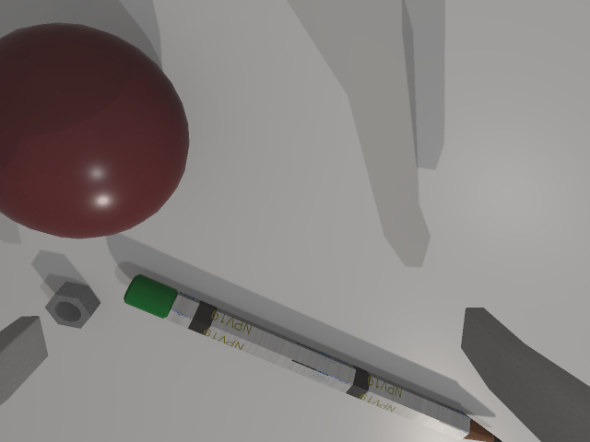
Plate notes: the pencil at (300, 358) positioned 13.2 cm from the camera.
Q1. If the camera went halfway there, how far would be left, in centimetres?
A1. 6.6 cm

